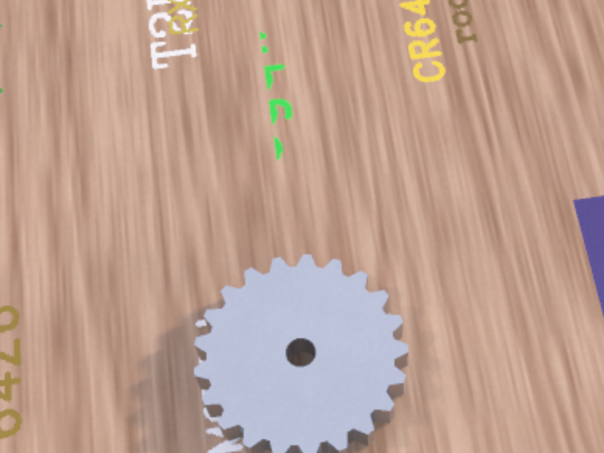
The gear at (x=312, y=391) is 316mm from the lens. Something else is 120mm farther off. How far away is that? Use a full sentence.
It works out to 436mm.

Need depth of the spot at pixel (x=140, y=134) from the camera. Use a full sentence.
The camera is separated from the spot at pixel (x=140, y=134) by 367mm.

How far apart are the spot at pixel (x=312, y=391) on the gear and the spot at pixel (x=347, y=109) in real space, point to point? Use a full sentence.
Between the spot at pixel (x=312, y=391) on the gear and the spot at pixel (x=347, y=109), the distance is 95mm.

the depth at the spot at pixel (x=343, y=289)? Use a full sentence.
In camera coordinates, the spot at pixel (x=343, y=289) has a depth of 328mm.

